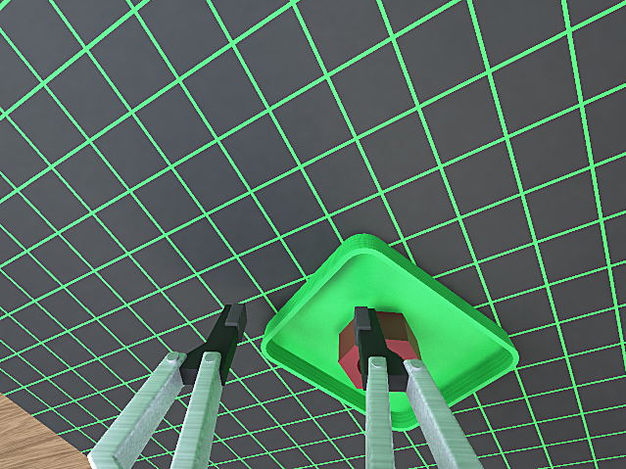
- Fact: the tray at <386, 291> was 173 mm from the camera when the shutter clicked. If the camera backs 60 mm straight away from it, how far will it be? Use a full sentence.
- That comes to 233 mm.
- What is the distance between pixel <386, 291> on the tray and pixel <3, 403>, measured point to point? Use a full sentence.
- A string stretched from pixel <386, 291> on the tray to pixel <3, 403> would measure 1915 mm.
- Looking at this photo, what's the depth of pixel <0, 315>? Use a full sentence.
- The camera sees pixel <0, 315> at a depth of 215 mm.
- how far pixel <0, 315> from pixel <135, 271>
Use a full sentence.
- Measured point to point, pixel <0, 315> and pixel <135, 271> are 112 mm apart.
